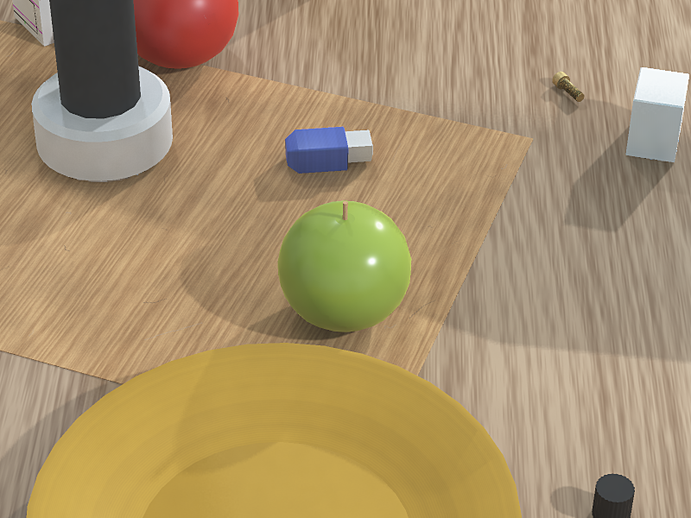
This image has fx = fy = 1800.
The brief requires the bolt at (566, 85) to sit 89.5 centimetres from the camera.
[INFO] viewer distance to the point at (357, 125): 105.2 centimetres
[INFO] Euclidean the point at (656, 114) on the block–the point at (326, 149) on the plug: 18.6 centimetres
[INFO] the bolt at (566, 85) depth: 107.4 centimetres
